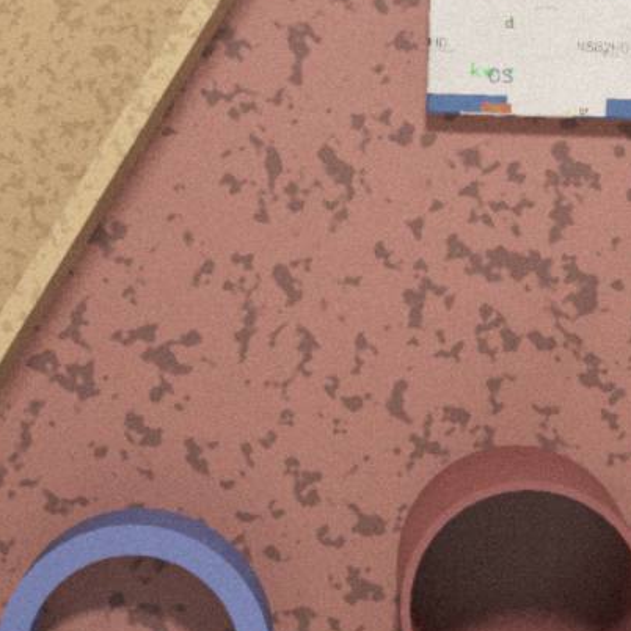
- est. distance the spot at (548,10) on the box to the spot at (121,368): 0.2 metres.
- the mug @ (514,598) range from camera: 1.36 metres.
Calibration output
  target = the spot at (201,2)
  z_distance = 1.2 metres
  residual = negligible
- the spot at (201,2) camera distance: 1.2 metres.
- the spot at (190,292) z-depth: 1.32 metres.
